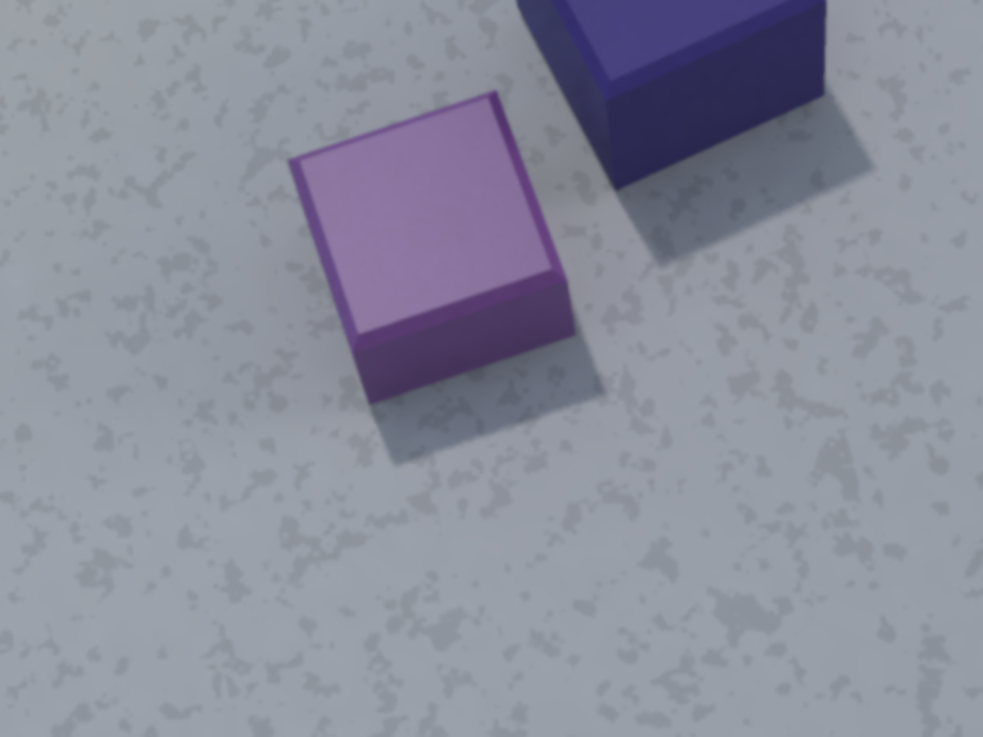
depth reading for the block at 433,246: 0.314 meters
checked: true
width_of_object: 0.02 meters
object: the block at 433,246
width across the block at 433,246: 0.02 meters
